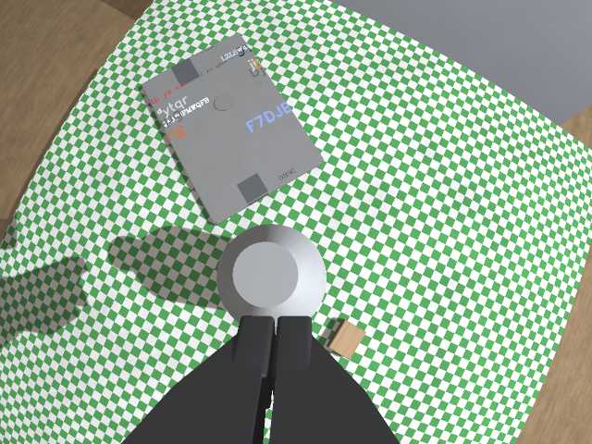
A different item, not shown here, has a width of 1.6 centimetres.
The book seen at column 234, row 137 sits 39.2 centimetres from the camera.
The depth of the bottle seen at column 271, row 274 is 17.8 centimetres.
